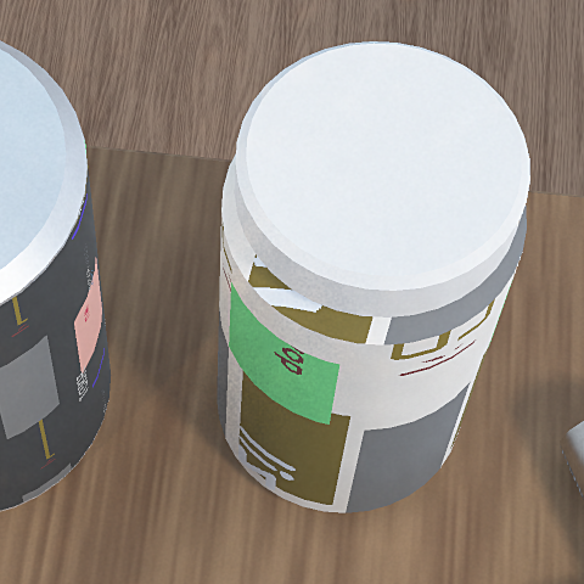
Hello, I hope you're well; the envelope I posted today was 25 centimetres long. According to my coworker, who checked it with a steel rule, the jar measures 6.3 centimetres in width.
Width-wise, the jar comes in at 6.3 centimetres.
